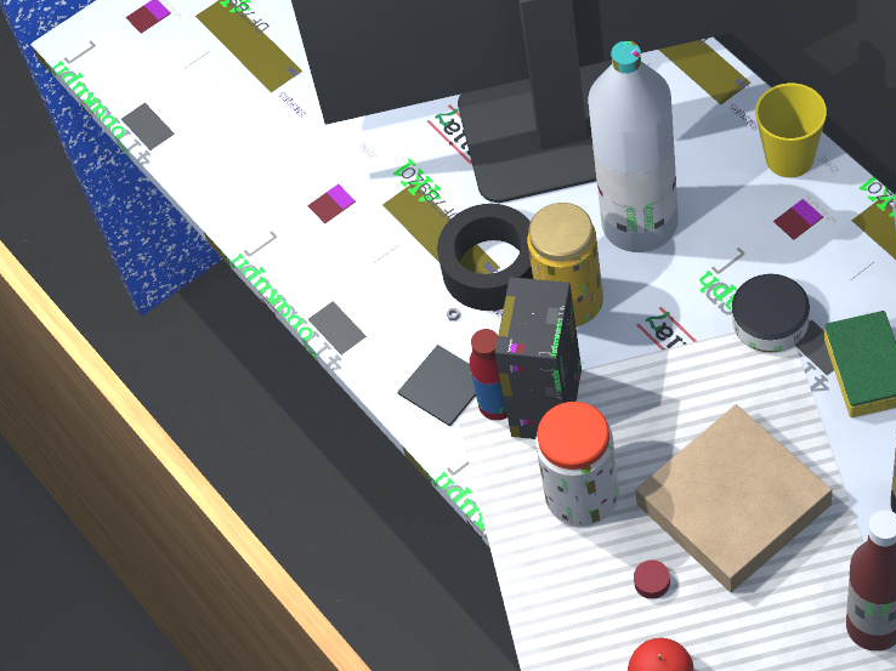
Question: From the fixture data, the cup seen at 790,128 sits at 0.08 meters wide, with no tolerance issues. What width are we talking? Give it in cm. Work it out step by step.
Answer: True size ≈ 8.0 cm (your figure)
Answer: 8.0 cm
